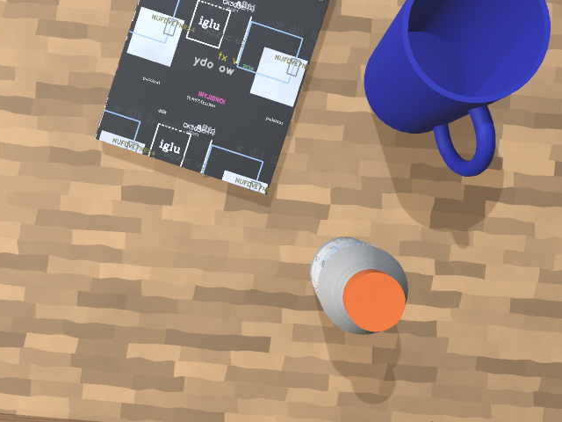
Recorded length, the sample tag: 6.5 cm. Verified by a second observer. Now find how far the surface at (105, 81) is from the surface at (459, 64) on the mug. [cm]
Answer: 25.5 cm
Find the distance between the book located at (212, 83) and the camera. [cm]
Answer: 34 cm
